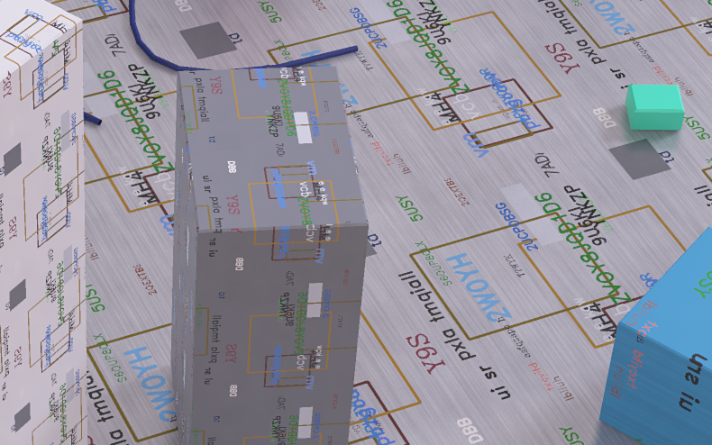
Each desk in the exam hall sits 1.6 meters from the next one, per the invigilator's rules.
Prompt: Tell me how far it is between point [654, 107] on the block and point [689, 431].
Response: approx. 0.217 meters

